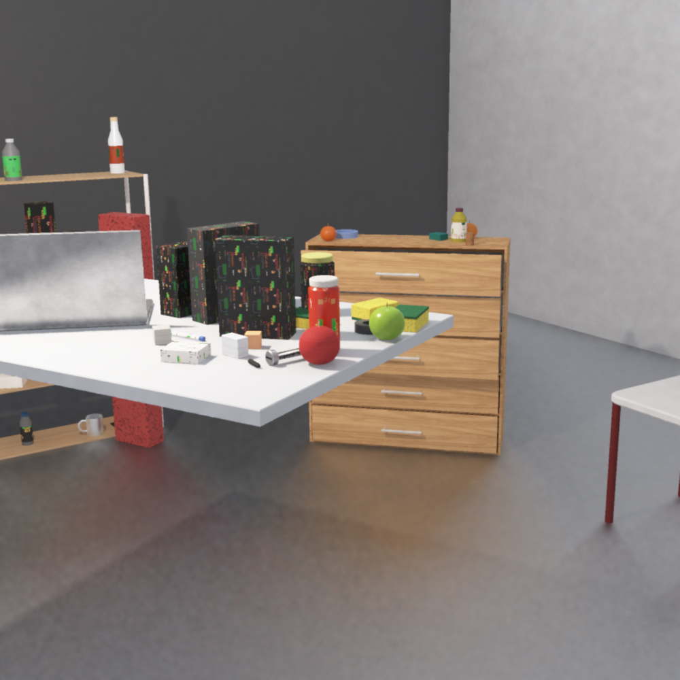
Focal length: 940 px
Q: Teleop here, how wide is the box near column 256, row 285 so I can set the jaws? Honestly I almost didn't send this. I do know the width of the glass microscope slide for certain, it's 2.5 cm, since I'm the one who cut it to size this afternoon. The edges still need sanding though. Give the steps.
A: Depth ≈ 200.1 cm
Edges: (217, 288), (295, 286)
Size in the image = √((295 - 217)² + (288 - 286)²) = 78 px
True size = depth · size in the image / focal length = 200.1 · 78 / 940 = 16.6 cm
